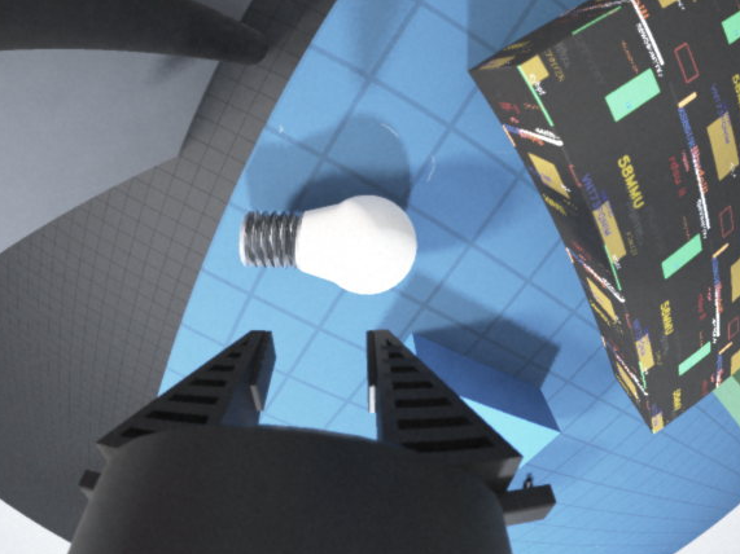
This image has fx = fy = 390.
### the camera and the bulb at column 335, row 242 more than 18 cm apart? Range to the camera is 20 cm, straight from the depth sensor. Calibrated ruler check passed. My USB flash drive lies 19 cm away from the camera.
yes

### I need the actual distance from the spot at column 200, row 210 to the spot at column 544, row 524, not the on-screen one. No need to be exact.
132 cm

